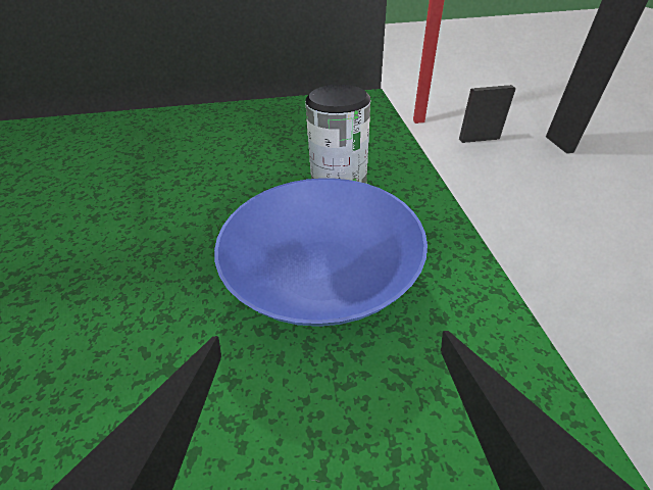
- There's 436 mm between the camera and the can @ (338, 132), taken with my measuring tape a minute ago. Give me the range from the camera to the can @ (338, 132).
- That's given as 436 mm.
